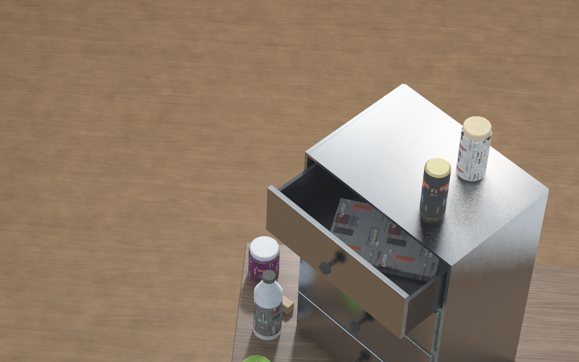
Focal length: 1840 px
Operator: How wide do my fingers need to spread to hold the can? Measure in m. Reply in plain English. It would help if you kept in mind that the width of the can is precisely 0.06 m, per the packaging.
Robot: Using the given value, 0.06 m.
